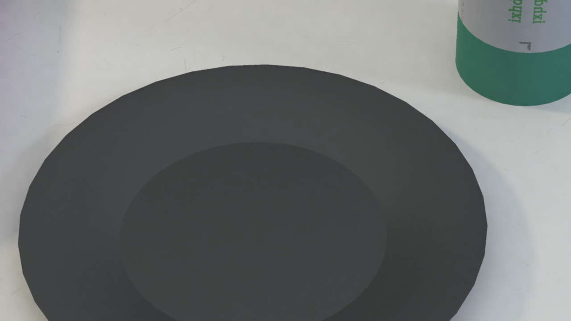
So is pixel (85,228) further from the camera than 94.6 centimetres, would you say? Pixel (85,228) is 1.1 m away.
yes
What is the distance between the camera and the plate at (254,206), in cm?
111.7 centimetres
